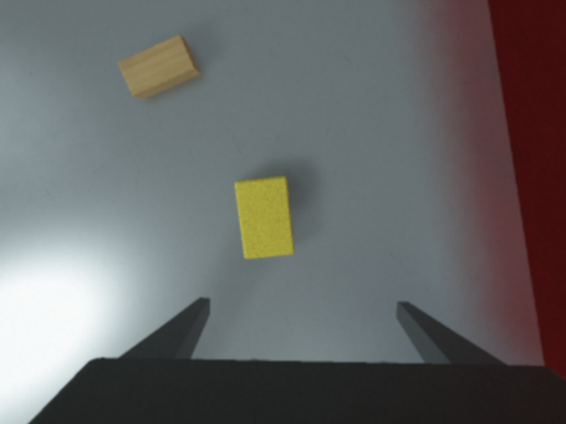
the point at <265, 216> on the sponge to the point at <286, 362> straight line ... 12.9 inches
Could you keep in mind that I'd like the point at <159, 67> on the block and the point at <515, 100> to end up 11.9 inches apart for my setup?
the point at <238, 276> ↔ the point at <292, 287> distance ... 3 inches
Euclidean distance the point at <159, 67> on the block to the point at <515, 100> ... 26.2 inches
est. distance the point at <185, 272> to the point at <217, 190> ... 4.7 inches
